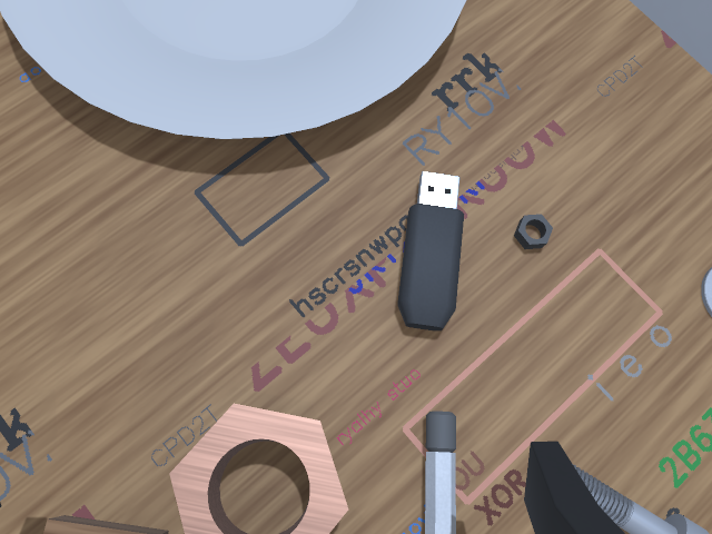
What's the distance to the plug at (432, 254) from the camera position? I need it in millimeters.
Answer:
185 mm
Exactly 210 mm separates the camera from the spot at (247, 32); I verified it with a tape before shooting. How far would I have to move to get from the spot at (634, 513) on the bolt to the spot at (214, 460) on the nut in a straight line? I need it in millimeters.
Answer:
110 mm
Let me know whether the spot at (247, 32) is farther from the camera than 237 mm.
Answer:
no
